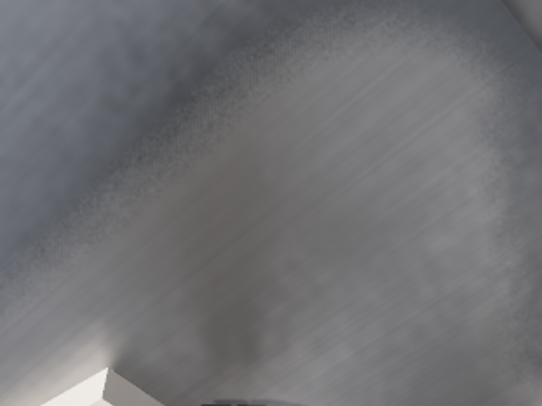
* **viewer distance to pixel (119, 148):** 8.1 cm
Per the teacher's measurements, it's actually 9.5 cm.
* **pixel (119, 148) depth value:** 9.5 cm
